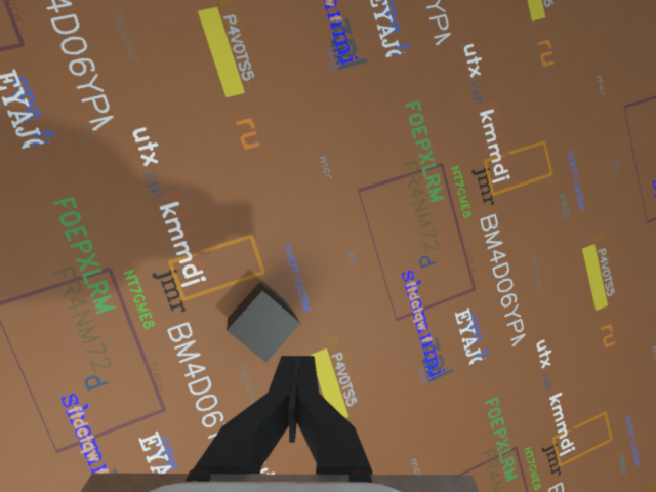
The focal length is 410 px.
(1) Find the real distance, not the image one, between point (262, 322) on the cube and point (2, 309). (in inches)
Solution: 5.8
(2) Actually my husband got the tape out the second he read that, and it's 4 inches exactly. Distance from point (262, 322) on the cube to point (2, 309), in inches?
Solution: 4
